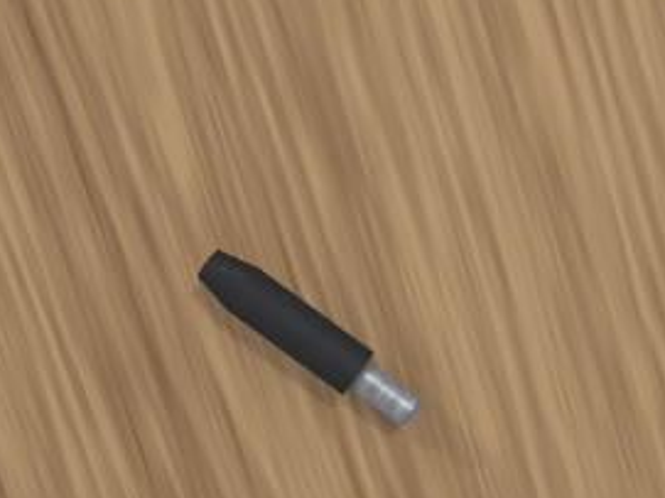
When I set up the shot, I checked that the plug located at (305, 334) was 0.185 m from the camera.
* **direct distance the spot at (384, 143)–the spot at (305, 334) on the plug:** 0.036 m
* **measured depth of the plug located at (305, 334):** 0.185 m
